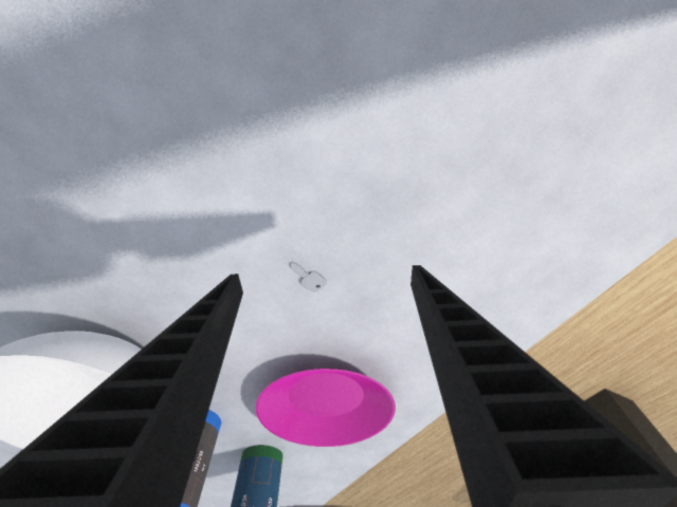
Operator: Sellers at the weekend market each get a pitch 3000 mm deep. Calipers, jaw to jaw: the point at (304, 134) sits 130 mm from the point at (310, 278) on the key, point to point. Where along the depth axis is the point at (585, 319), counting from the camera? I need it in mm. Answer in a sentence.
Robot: The camera is 1504 mm from the point at (585, 319).
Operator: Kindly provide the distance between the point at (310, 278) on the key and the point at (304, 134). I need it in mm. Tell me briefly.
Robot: 130 mm, going by the figure you gave.
